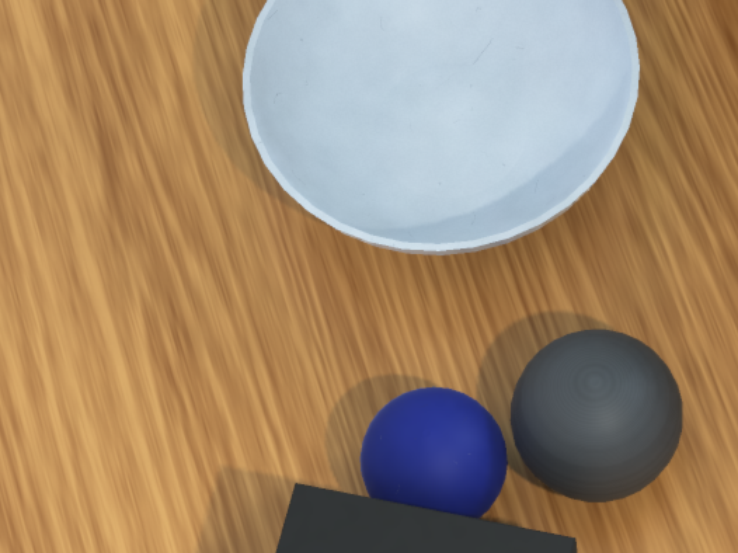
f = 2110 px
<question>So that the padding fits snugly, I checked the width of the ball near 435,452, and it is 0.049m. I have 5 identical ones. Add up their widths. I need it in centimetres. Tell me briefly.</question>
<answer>That comes to 24.5 cm.</answer>
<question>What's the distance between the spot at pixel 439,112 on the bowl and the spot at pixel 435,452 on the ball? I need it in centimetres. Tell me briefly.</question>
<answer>I get 16.4 cm.</answer>
